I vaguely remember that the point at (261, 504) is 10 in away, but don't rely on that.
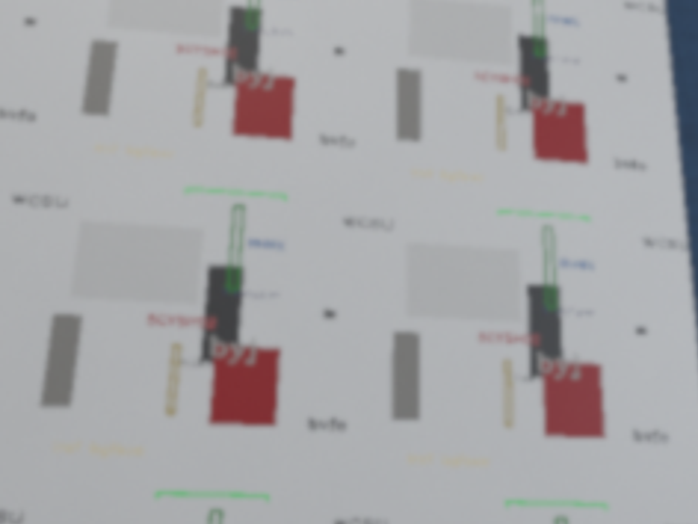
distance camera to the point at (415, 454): 9 in
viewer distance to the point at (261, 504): 9 in
